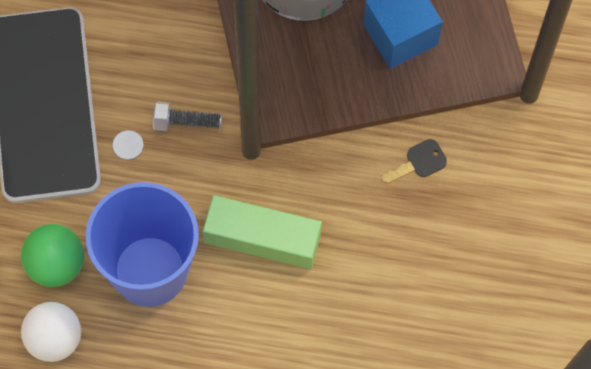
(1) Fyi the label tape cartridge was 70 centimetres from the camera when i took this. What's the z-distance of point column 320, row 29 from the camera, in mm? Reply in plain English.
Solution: I'd say 1305 mm.
